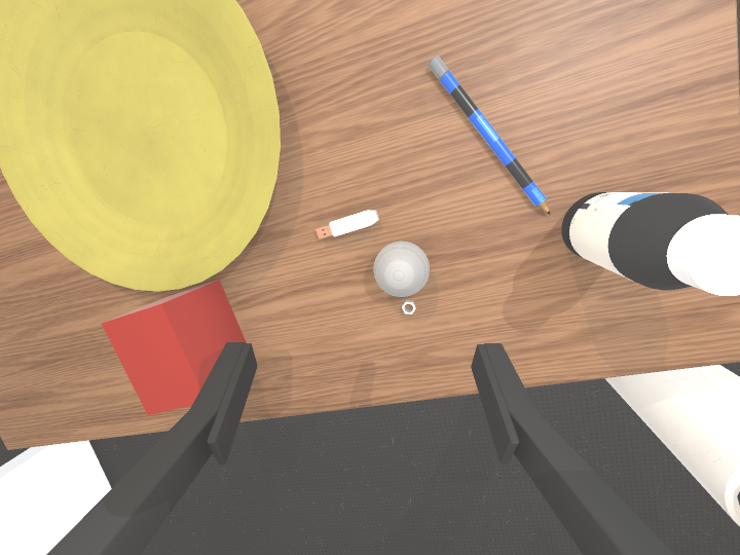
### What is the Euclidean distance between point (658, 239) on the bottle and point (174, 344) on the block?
Straight line: 28.4 cm.

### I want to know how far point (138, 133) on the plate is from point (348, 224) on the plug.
About 18.6 cm apart.

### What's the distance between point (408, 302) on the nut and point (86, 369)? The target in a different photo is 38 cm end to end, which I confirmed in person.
They're about 33.7 cm apart.

